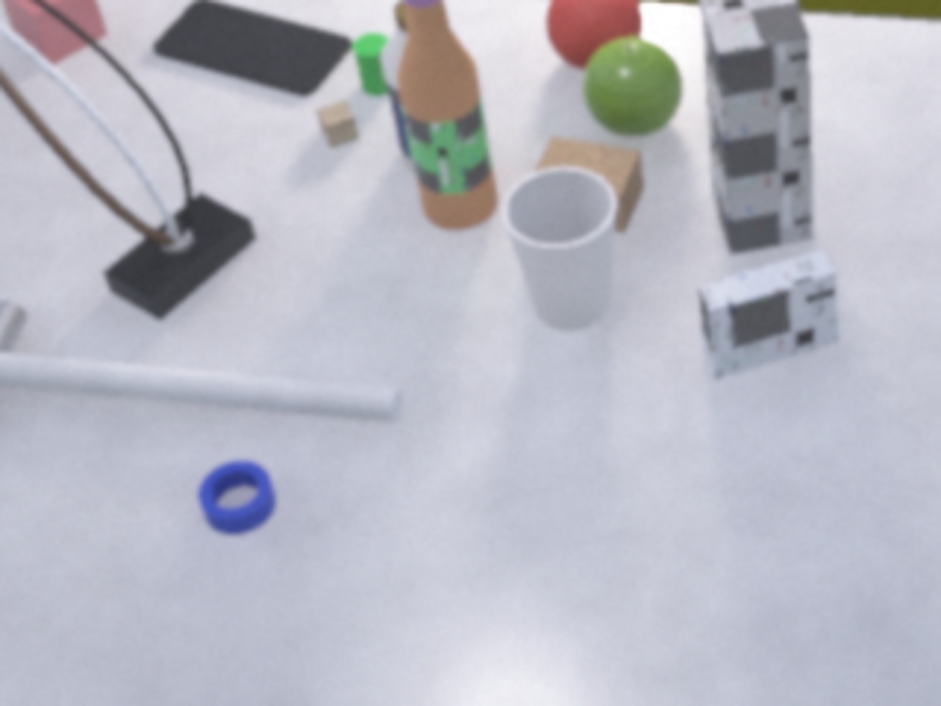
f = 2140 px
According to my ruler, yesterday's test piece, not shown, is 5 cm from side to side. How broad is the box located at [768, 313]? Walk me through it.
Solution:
Depth: about 153.1 cm
Edges: (704, 333), (836, 294)
Apparent size = sqrt((836 - 704)^2 + (333 - 294)^2) = 138 px
Physical size = depth * apparent size / focal length = 153.1 * 138 / 2140 = 9.9 cm
